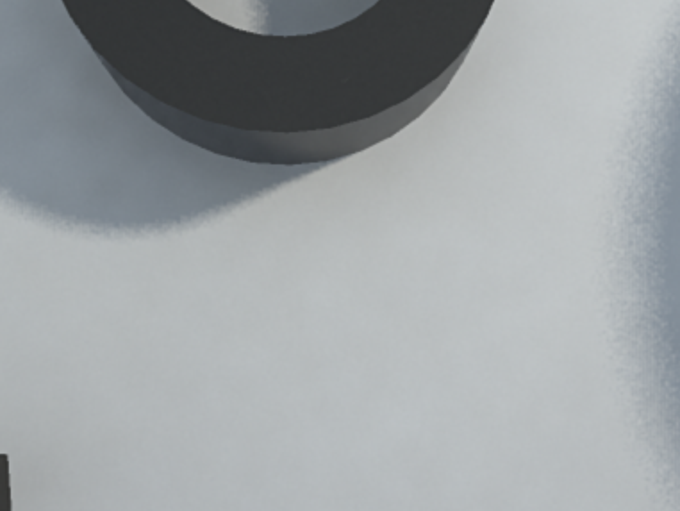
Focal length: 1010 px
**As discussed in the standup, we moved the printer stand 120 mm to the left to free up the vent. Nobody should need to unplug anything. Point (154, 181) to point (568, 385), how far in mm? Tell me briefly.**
Measured point to point, point (154, 181) and point (568, 385) are 60 mm apart.

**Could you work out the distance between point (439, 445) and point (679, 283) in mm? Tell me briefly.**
The straight-line distance between point (439, 445) and point (679, 283) is 39 mm.

